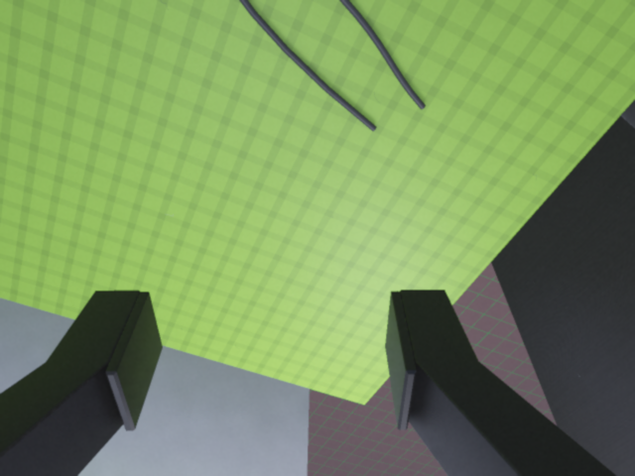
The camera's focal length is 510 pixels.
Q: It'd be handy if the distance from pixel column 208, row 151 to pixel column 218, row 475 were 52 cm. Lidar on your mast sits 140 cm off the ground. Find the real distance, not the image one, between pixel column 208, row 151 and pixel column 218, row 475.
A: Around 42.5 cm
